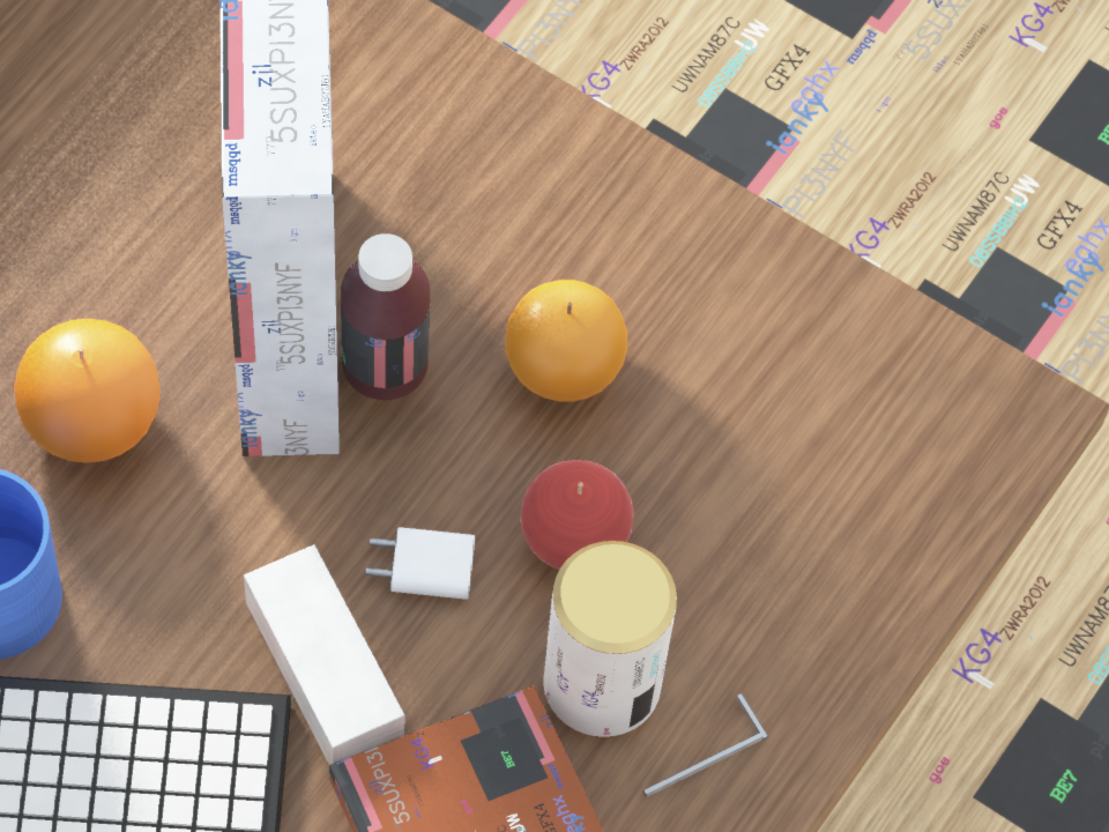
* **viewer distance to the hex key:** 1.86 metres
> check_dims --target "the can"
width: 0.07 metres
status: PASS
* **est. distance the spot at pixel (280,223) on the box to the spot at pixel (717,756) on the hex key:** 0.43 metres
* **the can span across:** 0.07 metres
